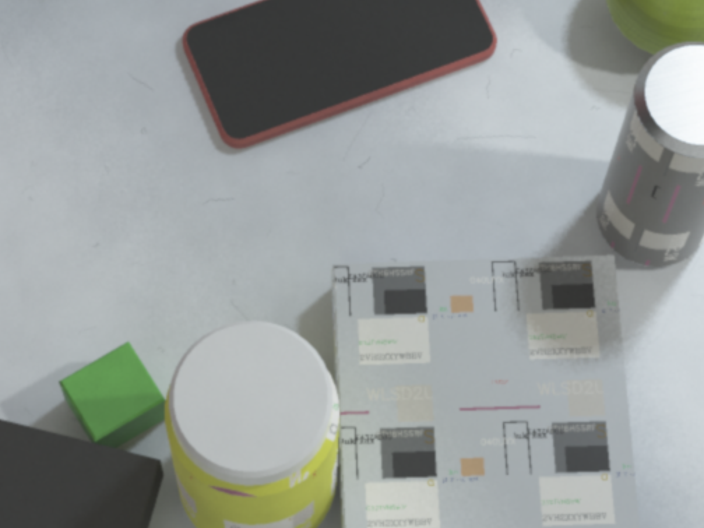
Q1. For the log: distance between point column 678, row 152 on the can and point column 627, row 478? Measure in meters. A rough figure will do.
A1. 0.15 metres

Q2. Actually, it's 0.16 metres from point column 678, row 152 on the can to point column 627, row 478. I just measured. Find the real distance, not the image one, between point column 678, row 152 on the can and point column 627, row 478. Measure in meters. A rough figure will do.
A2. 0.16 metres

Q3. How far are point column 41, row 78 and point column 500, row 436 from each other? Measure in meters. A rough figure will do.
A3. 0.31 metres

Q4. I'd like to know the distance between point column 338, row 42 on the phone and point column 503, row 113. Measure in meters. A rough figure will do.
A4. 0.09 metres

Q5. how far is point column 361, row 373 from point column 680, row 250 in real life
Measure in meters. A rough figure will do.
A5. 0.17 metres

